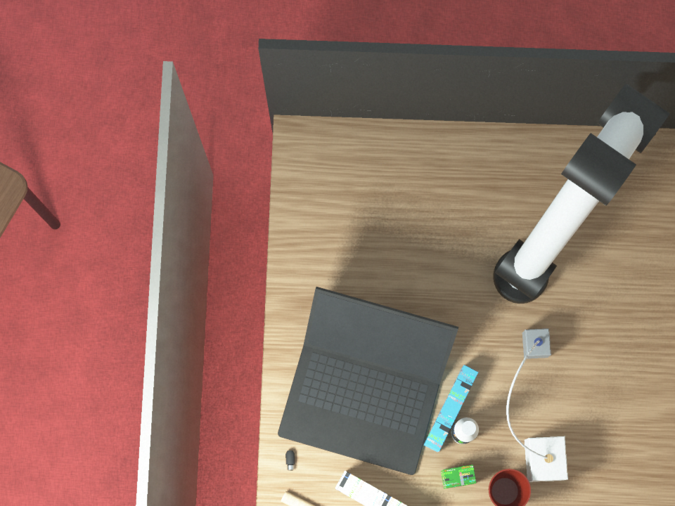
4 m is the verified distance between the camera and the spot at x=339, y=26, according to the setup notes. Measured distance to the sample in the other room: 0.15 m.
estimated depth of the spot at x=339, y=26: 4 m.
